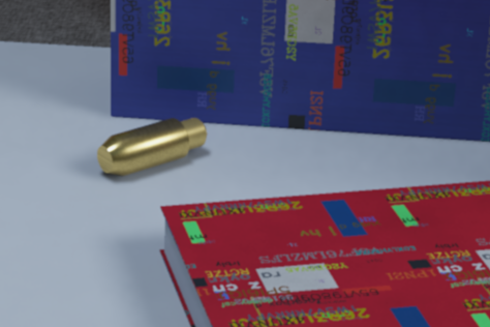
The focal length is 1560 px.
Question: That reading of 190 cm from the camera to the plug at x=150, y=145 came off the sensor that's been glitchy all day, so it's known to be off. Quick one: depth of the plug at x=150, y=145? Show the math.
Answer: Real size ≈ 1.8 cm
Edges: (146, 125), (157, 164)
Apparent size = √((157 − 146)² + (164 − 125)²) = 41 px
Distance from the camera = focal length × real size / apparent size = 1560 × 1.8 / 41 = 68.5 cm
